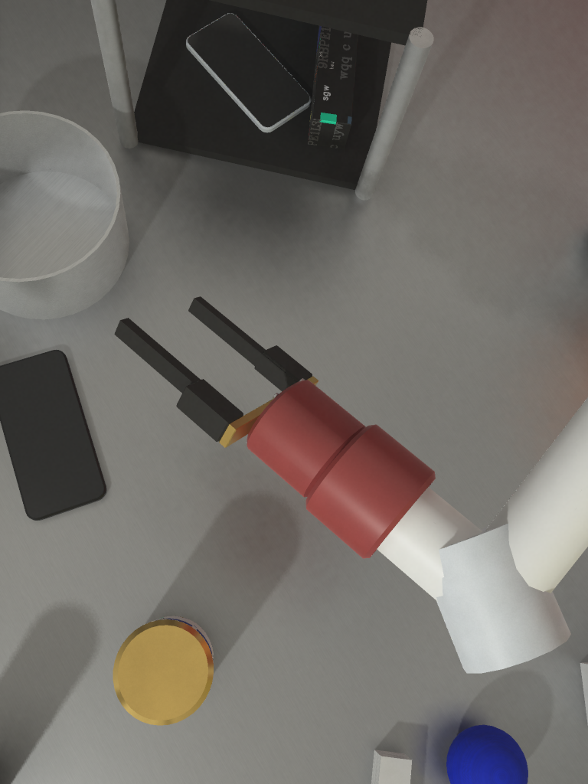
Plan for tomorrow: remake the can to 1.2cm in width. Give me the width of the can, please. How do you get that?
Depth: about 54.1 cm
Opposite edges: (113, 671), (213, 671)
Apparent span = 213 - 113 = 100 px
Focal length: about 730 px
True span = depth * apparent span / focal length = 54.1 * 100 / 730 = 7.4 cm
